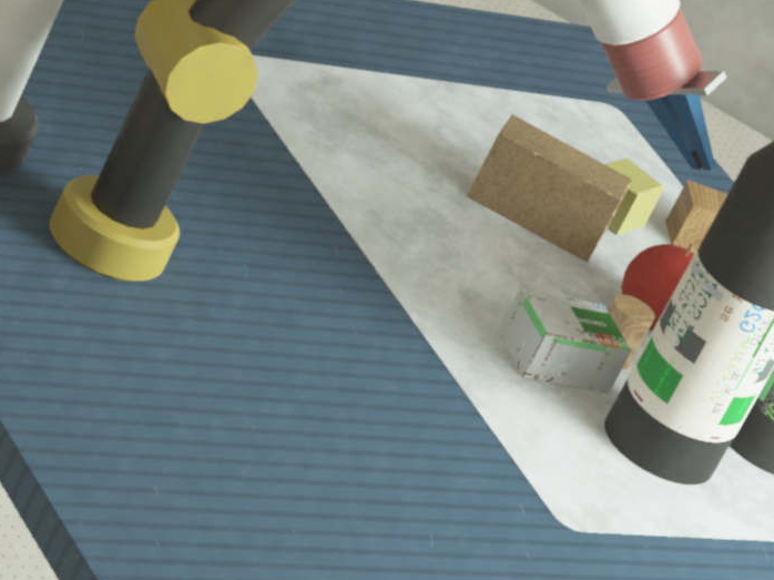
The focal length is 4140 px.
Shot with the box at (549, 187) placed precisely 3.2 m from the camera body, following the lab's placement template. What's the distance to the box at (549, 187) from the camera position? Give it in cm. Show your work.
Depth = 320.0 cm (given)
No estimate is needed, so the answer is 320.0 cm.
